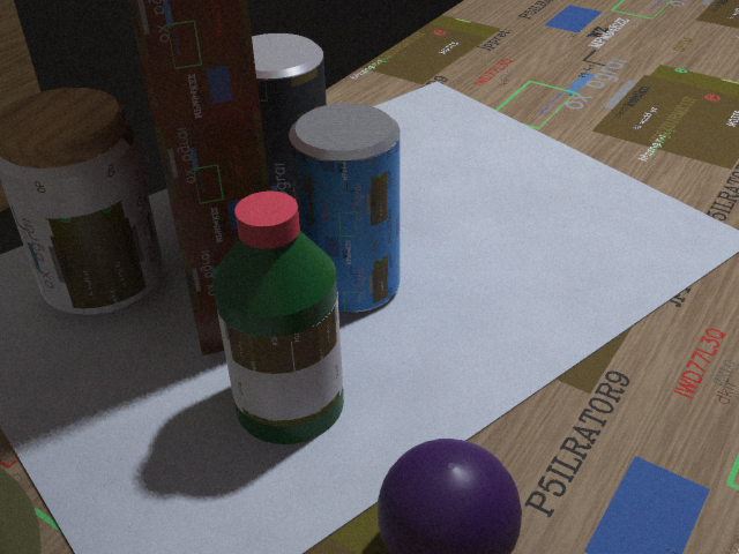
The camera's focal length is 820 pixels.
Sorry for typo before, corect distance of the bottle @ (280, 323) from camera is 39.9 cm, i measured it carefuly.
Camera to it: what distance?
39.9 cm
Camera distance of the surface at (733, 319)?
around 52.9 cm
